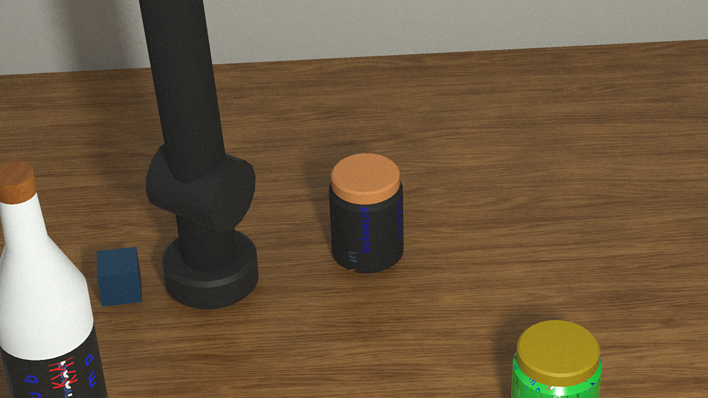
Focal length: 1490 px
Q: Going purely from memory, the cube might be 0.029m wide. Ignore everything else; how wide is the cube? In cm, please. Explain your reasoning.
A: Distance from the camera ≈ 139.8 cm
Endpoints: (97, 279), (140, 274)
Size in the image = sqrt((140 - 97)^2 + (279 - 274)^2) = 43 px
Real size = distance from the camera * size in the image / focal length = 139.8 * 43 / 1490 = 4.0 cm
